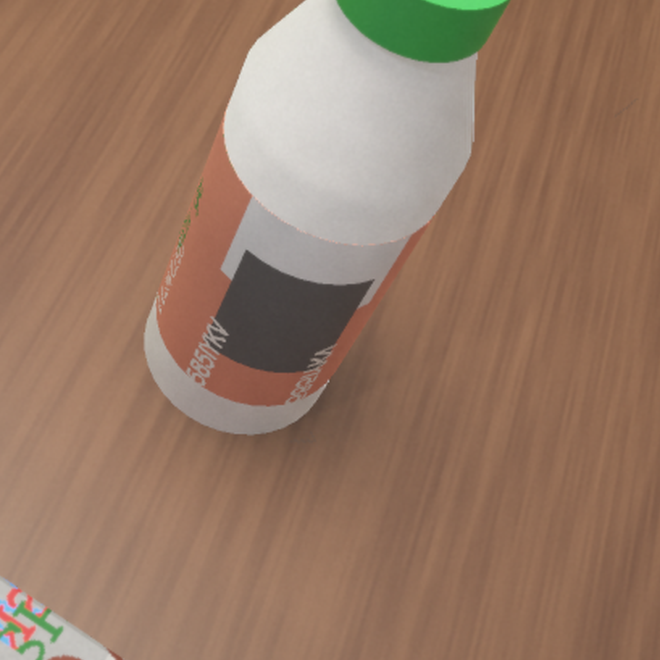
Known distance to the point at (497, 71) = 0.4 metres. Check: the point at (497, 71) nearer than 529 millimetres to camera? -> yes
